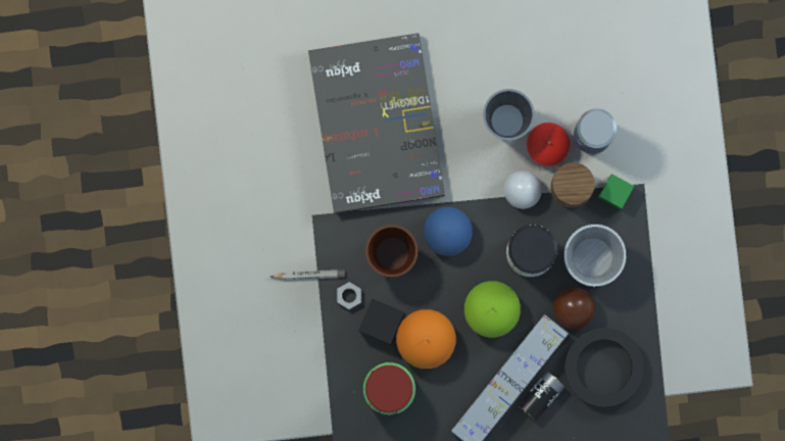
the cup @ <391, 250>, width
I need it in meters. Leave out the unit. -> 0.07
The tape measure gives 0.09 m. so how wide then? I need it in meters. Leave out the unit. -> 0.09
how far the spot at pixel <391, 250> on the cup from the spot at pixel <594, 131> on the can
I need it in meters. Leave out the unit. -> 0.43
